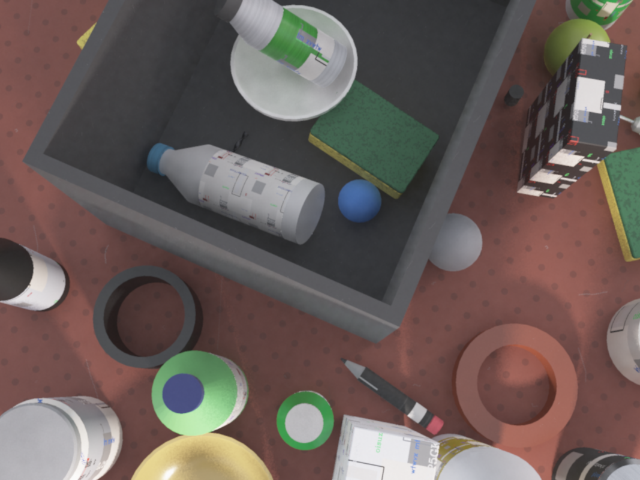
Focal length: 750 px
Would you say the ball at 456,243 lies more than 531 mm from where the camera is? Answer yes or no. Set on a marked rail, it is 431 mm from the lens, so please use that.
no

